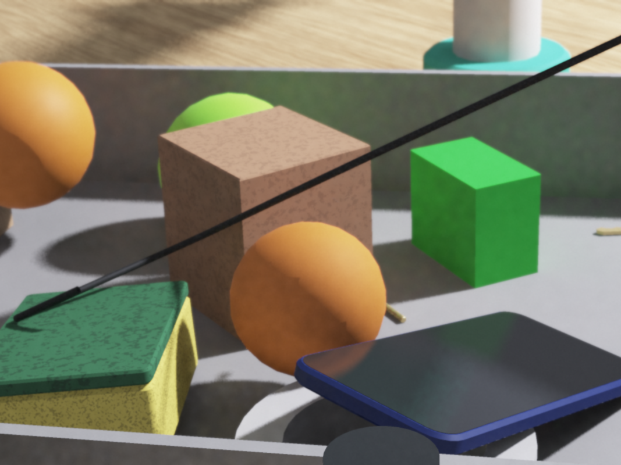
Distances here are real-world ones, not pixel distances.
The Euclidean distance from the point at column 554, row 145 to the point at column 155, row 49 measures 44.4 cm.
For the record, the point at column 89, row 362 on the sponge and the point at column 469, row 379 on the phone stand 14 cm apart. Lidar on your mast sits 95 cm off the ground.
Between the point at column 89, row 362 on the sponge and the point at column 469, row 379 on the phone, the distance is 14 cm.
